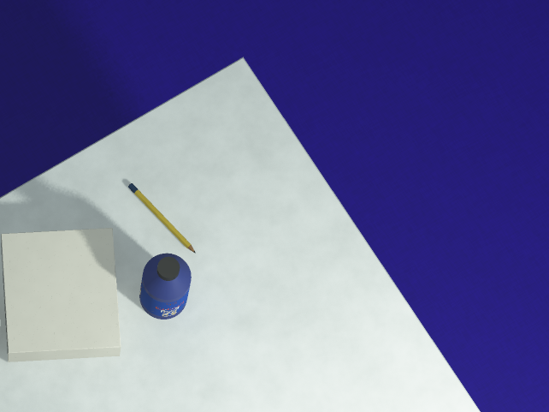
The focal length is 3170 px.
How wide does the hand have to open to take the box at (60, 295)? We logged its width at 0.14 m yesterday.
0.14 m
